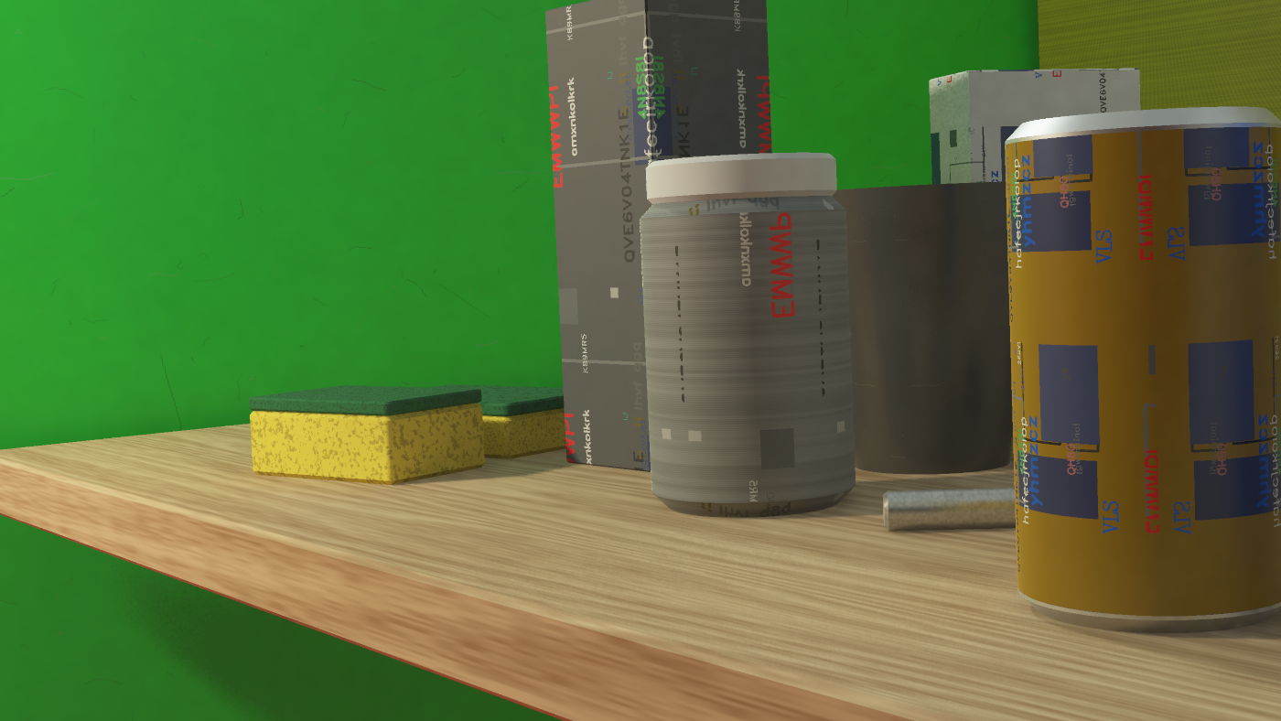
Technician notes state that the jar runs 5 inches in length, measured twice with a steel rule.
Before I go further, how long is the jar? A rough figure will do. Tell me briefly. 5 inches.
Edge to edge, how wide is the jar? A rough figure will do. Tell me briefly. 3 inches wide.
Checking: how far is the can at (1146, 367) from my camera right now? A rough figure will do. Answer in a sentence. The camera is 16 inches from the can at (1146, 367).
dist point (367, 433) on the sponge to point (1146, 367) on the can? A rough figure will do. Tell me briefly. 16 inches
